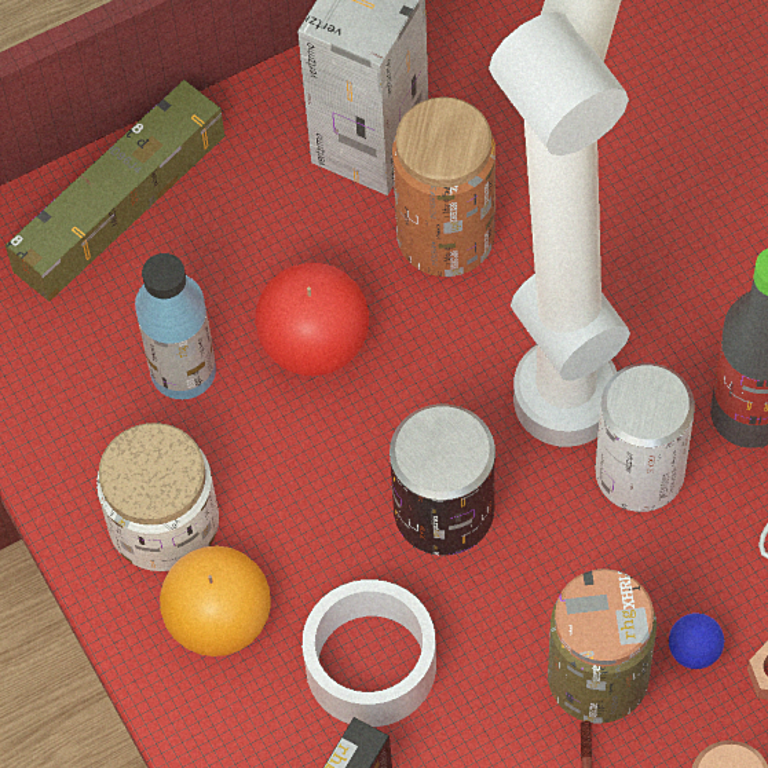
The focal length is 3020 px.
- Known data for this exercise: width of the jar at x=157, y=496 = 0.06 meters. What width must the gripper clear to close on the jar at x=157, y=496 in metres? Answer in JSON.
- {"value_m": 0.06}
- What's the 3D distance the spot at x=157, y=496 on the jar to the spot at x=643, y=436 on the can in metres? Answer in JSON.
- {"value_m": 0.26}
